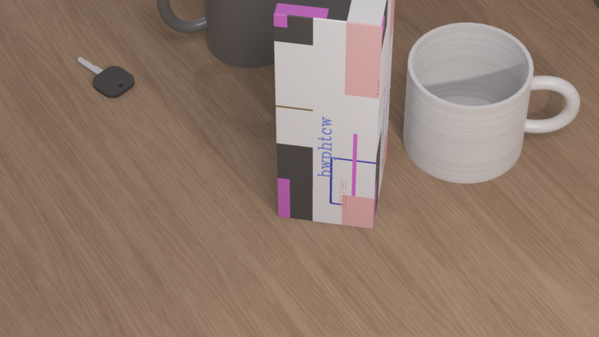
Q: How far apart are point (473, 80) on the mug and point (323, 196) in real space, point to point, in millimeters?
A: 166 millimeters
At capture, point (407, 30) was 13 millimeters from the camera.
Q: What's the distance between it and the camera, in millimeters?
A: 13 millimeters can't be right. It looks like about 1204 millimeters.
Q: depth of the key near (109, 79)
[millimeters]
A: 1162 millimeters
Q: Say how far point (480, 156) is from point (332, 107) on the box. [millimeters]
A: 144 millimeters
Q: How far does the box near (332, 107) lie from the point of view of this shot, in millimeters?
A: 981 millimeters
